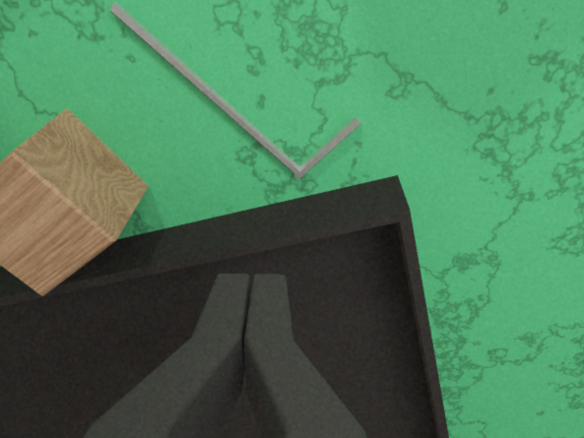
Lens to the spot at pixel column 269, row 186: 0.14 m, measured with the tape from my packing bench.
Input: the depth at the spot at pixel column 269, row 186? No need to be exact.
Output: 0.14 m.
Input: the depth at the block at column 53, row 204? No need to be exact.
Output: About 0.11 m.
